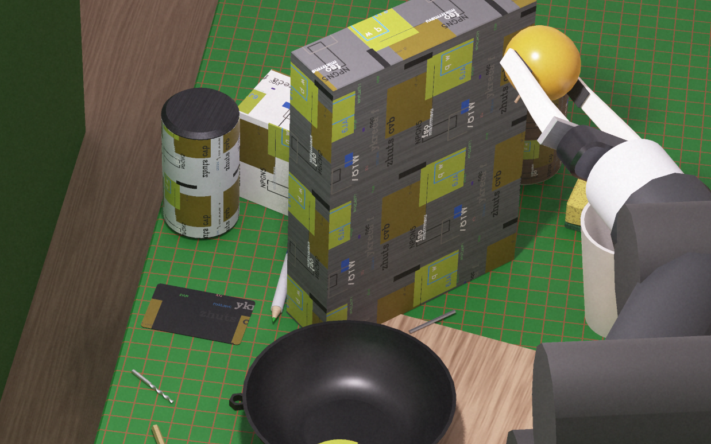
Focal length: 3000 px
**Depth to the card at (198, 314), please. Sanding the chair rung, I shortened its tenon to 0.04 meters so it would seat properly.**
2.52 meters

